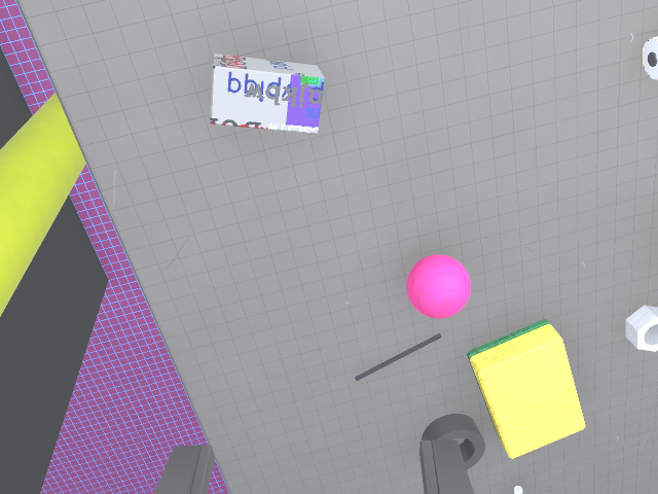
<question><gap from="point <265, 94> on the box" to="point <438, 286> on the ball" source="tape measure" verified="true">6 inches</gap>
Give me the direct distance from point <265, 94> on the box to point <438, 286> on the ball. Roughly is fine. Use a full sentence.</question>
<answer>The segment joining point <265, 94> on the box and point <438, 286> on the ball has a length of 6 inches.</answer>
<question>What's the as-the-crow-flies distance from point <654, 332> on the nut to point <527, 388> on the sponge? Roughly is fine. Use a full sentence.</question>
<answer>A string stretched from point <654, 332> on the nut to point <527, 388> on the sponge would measure 4 inches.</answer>
